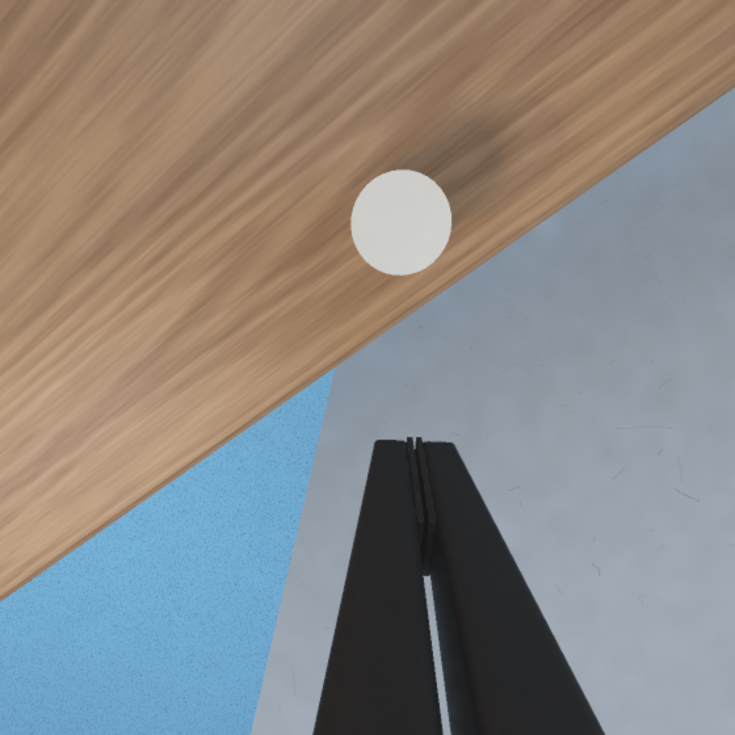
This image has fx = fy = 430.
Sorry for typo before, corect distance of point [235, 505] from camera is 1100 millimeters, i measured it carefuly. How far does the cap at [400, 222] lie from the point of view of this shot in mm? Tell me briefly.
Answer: The camera is 61 millimeters from the cap at [400, 222].
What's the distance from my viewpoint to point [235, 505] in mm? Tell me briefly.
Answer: Using the given value, 1100 millimeters.
